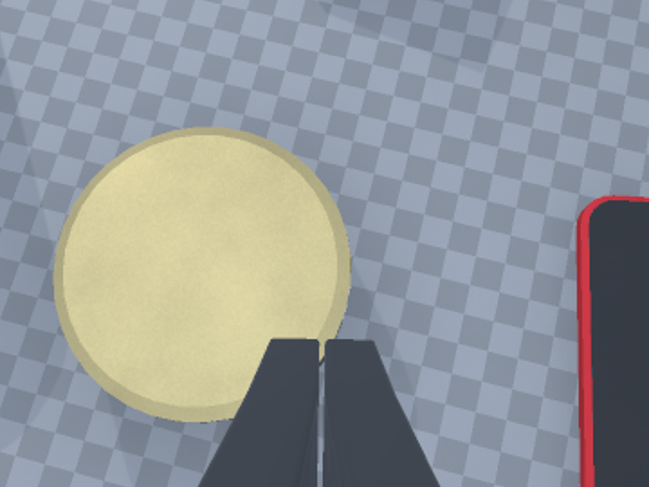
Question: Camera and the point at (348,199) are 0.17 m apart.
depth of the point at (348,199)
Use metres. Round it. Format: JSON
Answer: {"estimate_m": 0.17}

